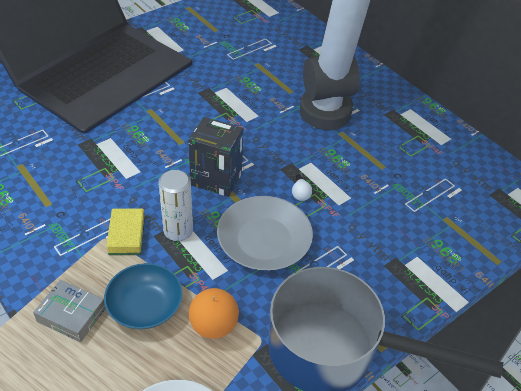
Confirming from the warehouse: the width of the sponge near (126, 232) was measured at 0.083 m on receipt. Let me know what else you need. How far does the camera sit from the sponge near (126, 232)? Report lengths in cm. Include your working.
Physical size ≈ 8.3 cm (as stated)
Edges: (108, 230), (143, 233)
Size in the image = √((143 - 108)² + (233 - 230)²) = 35 px
Focal length ≈ 650 px
Distance from the camera = focal length × physical size / size in the image = 650 × 8.3 / 35 = 154.1 cm
